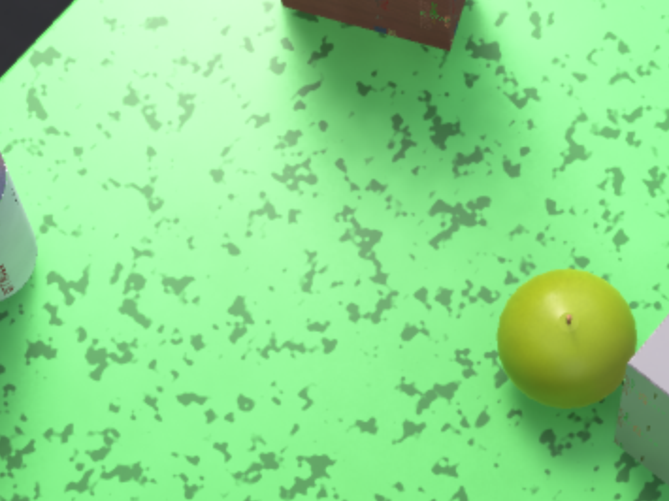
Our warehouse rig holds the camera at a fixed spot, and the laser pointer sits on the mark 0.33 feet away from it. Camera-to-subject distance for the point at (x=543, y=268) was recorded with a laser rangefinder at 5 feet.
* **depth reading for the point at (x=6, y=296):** 5 feet
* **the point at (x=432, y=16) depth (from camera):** 5 feet
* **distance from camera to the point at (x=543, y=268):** 5 feet
